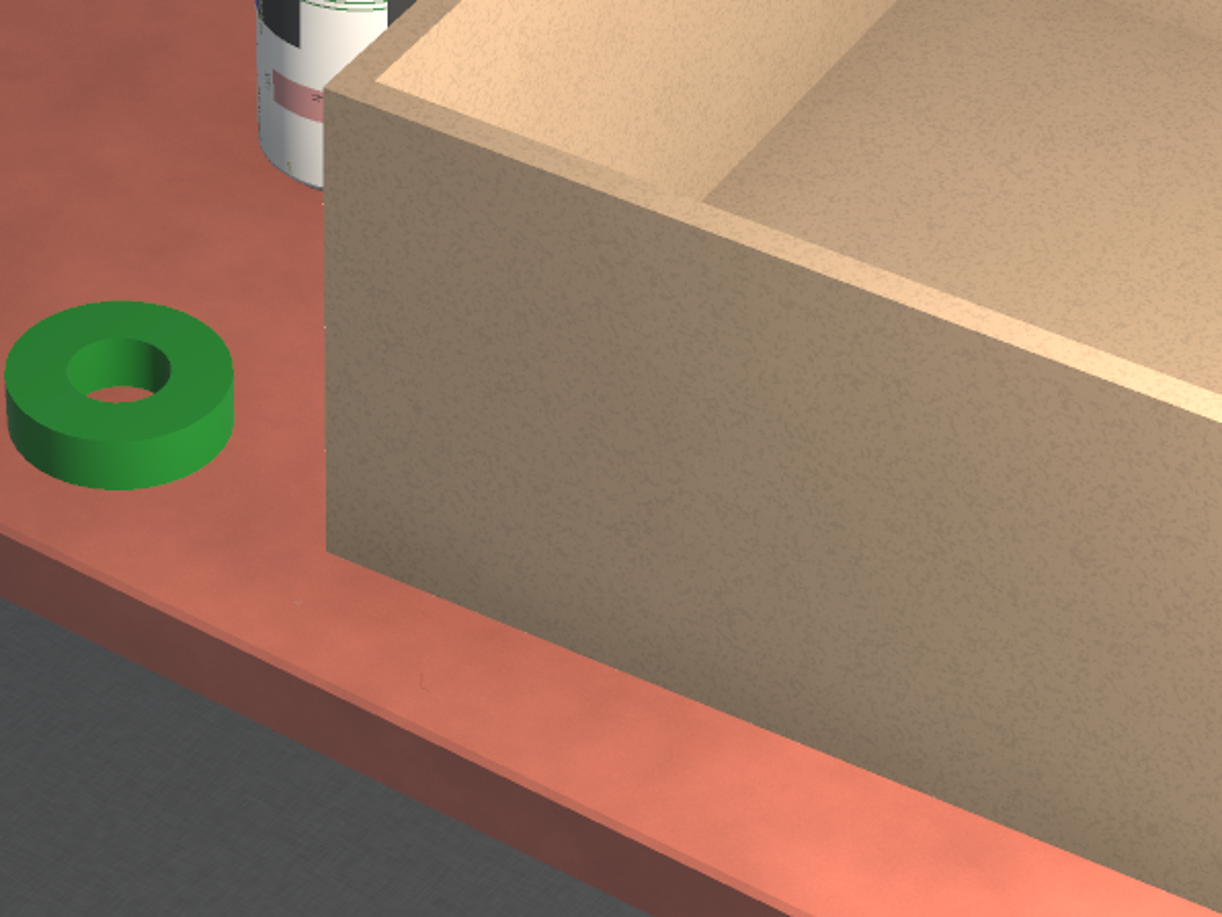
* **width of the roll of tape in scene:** 0.07 m.
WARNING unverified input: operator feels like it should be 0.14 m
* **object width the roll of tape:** 0.07 m.
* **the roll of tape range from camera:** 1.64 m.
